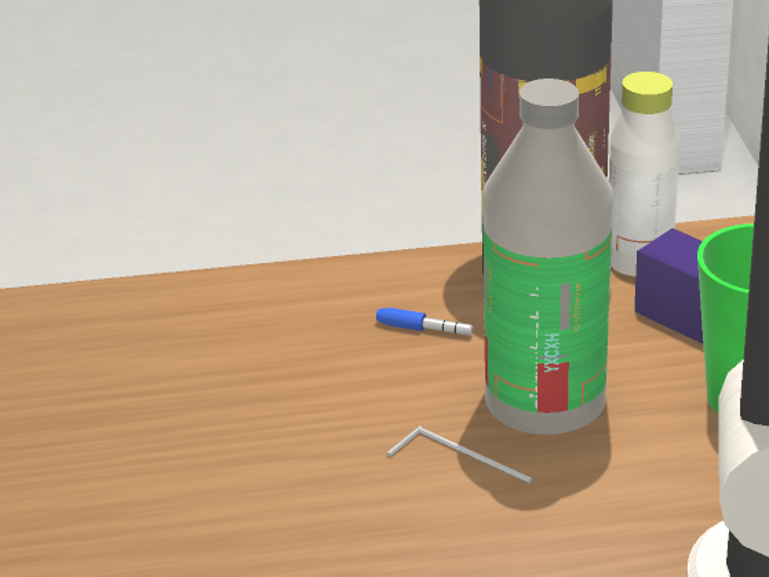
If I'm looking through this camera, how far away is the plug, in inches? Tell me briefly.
That's 40.8 in.
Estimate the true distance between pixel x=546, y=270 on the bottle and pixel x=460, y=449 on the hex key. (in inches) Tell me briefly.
My estimate is 4.5 in.
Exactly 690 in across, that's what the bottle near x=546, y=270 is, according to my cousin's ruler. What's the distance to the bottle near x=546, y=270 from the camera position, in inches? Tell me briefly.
I'd say 35.7 in.
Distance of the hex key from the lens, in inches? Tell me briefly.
Its depth is about 37.3 in.
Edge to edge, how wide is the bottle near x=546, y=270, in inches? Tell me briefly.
690 in can't be right. It looks like about 2.6 in.
